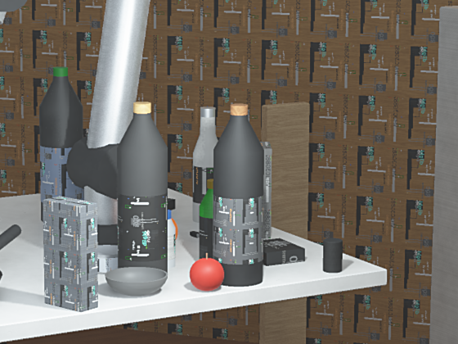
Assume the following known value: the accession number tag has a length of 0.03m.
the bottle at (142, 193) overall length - 0.29m
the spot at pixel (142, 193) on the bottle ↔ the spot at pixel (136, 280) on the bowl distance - 0.15m
